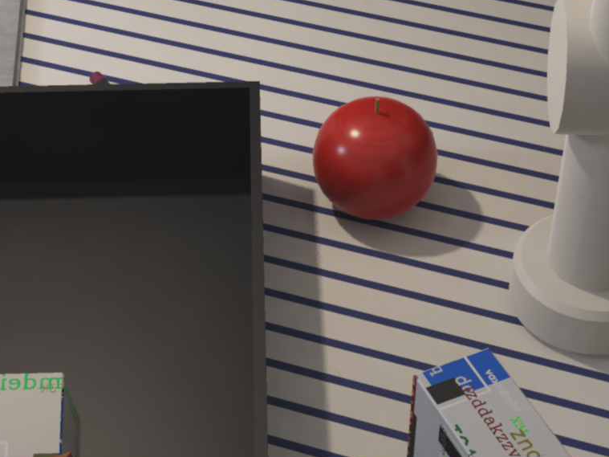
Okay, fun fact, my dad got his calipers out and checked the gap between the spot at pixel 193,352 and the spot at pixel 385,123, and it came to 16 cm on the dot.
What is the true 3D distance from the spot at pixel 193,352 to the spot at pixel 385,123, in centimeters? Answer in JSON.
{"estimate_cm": 16}
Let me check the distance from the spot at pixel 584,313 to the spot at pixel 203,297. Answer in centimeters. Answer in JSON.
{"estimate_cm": 19.8}
